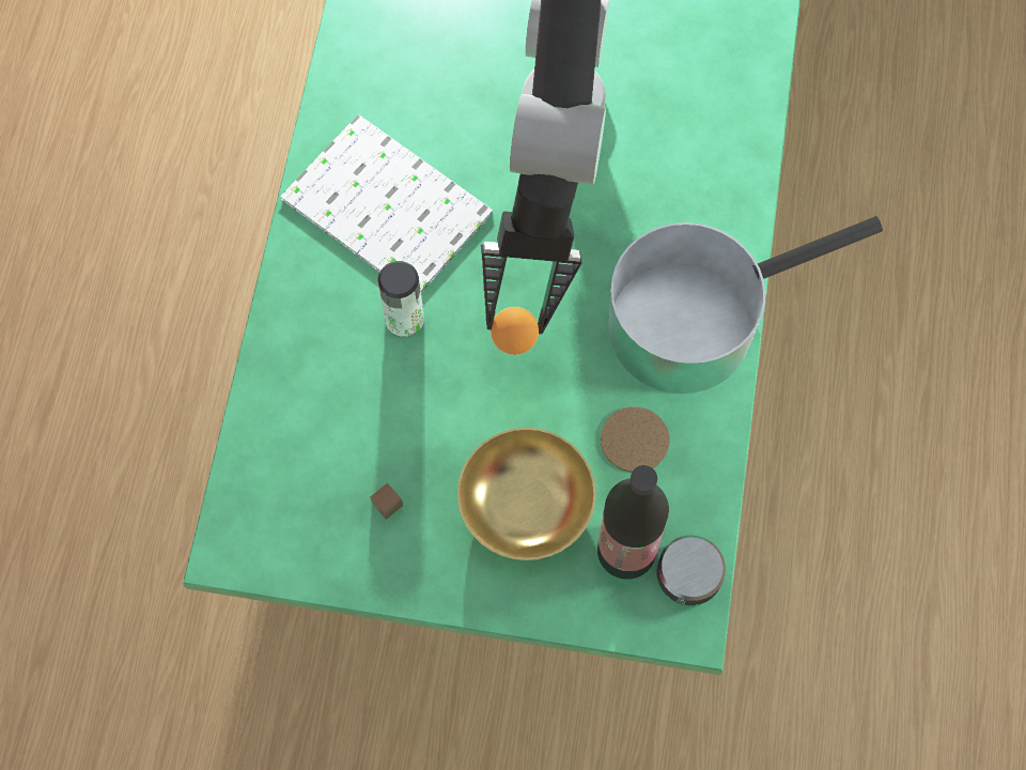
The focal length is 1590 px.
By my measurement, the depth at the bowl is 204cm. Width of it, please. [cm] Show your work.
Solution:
Distance from the camera ≈ 204.0 cm (from the question)
Endpoints: (457, 494), (595, 494)
Span in pixels = 595 − 457 = 138 px
Actual span = distance from the camera × span in pixels ÷ focal length = 204.0 × 138 ÷ 1590 = 17.7 cm
